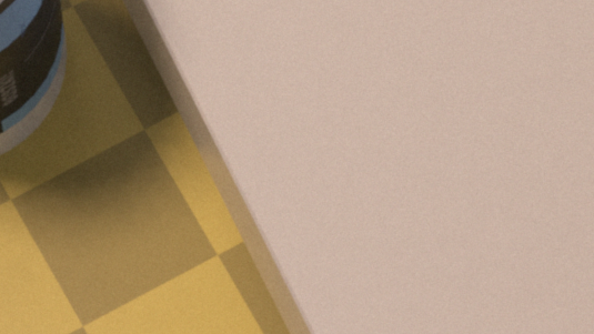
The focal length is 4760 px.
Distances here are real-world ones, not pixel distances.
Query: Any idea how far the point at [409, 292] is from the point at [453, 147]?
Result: It comes to 4 centimeters.
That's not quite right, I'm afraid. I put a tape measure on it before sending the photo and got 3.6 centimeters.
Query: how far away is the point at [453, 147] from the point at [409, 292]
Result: 3.6 centimeters
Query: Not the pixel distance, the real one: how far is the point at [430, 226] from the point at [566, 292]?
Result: It comes to 3.4 centimeters.
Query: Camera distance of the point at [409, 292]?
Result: It's 106.4 centimeters away.
